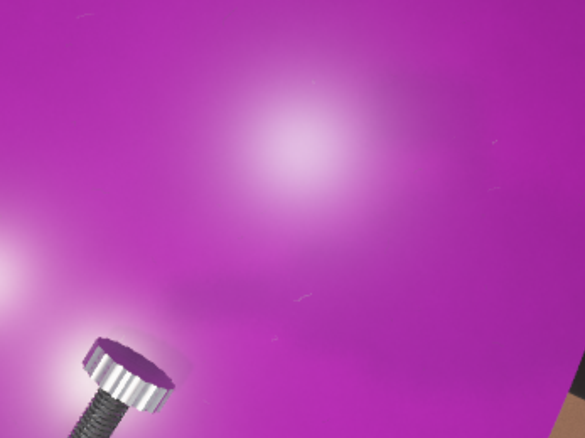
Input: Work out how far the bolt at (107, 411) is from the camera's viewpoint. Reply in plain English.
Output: It's 20.8 cm away.
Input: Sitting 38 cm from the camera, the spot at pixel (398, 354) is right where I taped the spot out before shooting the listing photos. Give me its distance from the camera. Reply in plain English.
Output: You said it's 38 cm.
